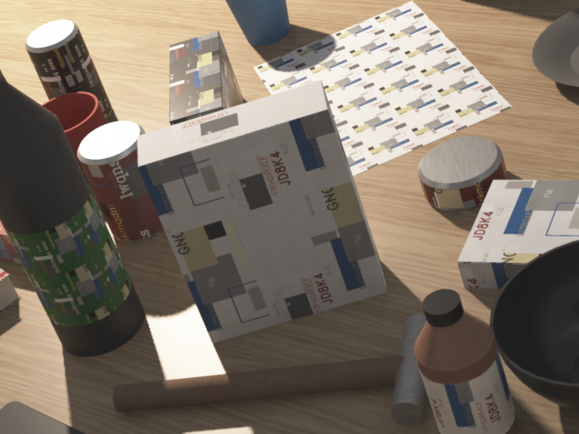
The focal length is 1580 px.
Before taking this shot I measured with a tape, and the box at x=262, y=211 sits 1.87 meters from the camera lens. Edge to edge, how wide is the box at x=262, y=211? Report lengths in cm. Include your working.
Depth = 187.0 cm (from the question)
Edges: (169, 242), (355, 185)
Size in the image = √((355 − 169)² + (242 − 185)²) = 195 px
Actual size = depth × size in the image ÷ focal length = 187.0 × 195 ÷ 1580 = 23.1 cm
